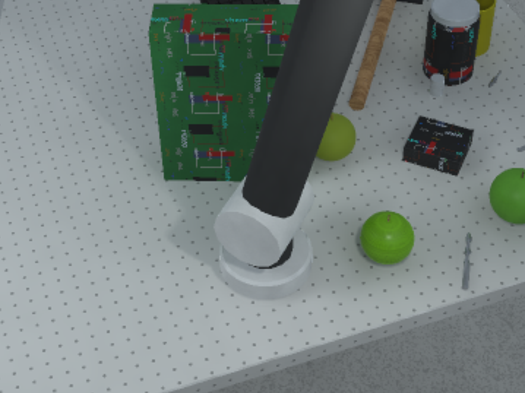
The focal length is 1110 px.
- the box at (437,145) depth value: 162 cm
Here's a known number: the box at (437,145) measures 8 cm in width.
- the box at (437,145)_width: 8 cm
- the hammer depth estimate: 174 cm
